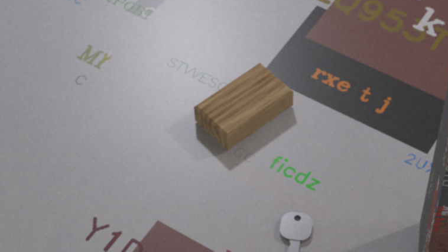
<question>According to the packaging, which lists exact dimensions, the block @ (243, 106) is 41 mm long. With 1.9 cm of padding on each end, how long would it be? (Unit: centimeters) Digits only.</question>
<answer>7.9</answer>
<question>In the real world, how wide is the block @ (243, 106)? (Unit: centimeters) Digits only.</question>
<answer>2.5</answer>
